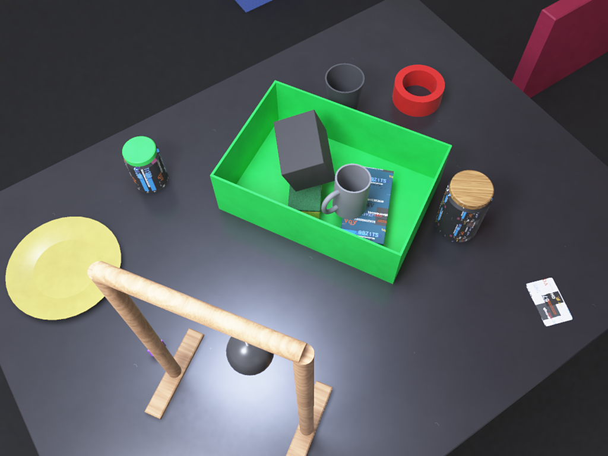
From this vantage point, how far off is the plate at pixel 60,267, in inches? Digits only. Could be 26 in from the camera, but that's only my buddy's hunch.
44.6

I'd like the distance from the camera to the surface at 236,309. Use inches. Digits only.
43

